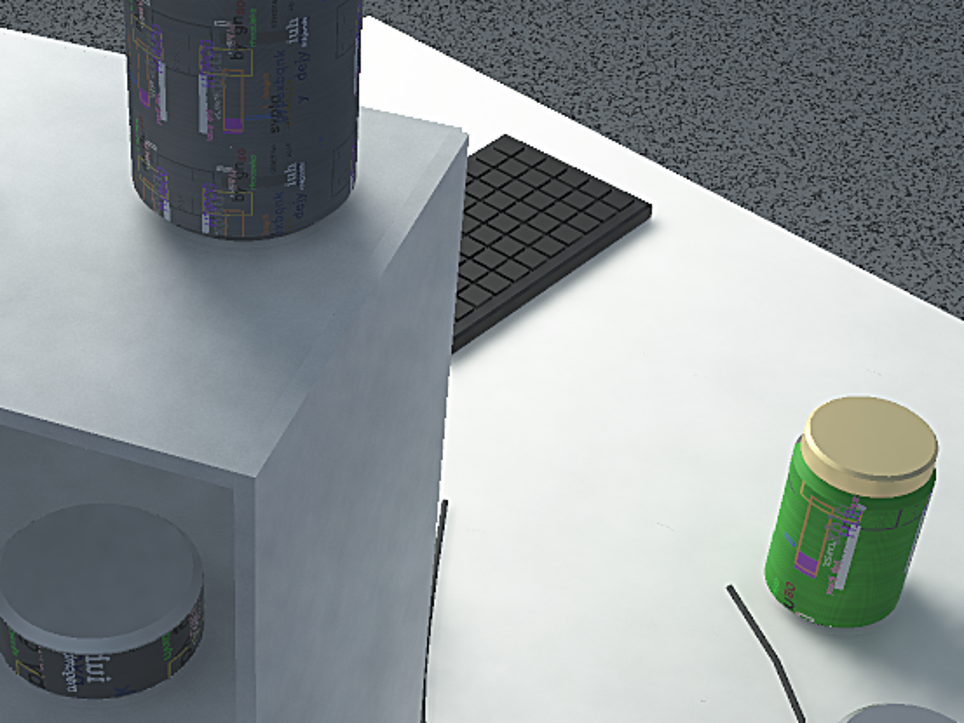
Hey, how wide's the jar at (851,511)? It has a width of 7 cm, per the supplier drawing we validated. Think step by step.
Actual size ≈ 7.0 cm (your figure)
There's nothing to calculate: the width is 7.0 cm.
